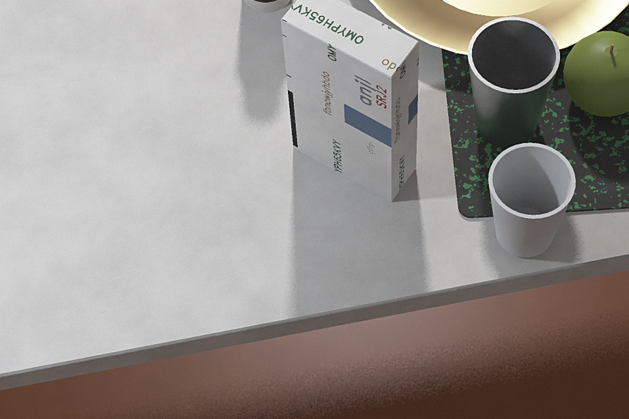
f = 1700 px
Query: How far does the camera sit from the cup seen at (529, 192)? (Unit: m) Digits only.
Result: 1.33
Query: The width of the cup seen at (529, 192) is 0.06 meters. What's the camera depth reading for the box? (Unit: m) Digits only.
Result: 1.19
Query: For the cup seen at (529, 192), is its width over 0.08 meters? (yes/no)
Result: no
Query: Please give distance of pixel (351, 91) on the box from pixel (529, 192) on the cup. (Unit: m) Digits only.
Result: 0.17
